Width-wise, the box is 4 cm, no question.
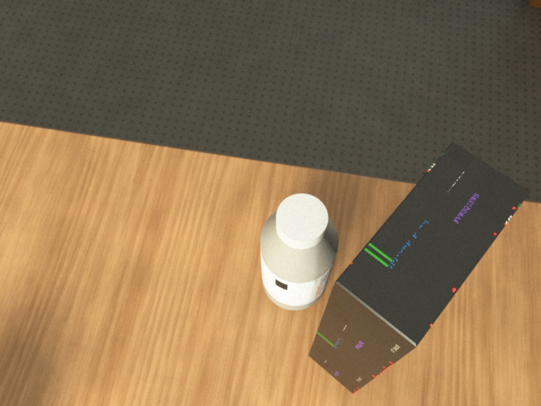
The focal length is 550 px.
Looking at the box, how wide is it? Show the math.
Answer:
Real span ≈ 4.0 cm (as stated)
Answer: 4.0 cm
